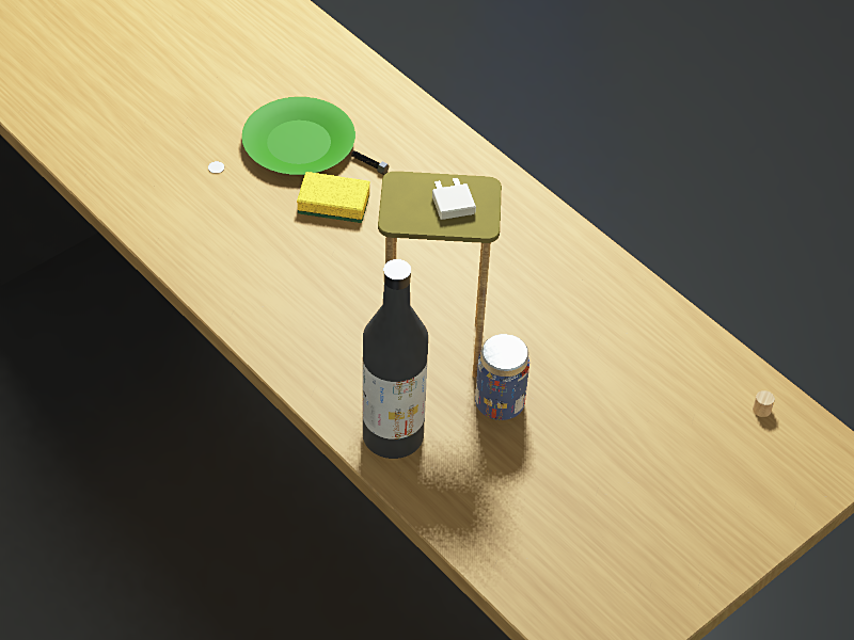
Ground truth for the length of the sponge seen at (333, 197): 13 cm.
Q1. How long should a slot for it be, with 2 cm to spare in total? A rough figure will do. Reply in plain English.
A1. Going by the figure you gave, it's 15 cm.

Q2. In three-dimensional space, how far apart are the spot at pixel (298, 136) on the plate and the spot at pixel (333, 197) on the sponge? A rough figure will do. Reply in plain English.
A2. 21 cm

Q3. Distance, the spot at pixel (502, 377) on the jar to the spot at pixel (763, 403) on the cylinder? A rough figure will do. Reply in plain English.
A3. 46 cm

